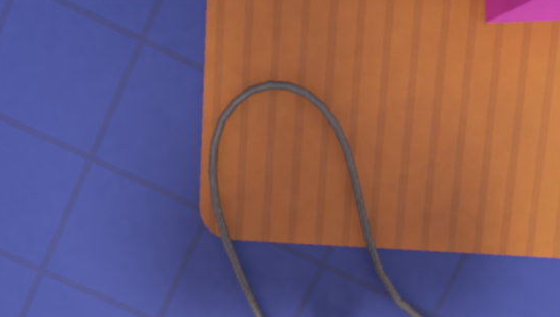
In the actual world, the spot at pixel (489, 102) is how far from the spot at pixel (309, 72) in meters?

0.079

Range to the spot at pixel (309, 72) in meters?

0.165

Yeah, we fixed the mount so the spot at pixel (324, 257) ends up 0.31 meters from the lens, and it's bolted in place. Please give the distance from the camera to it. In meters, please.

0.31

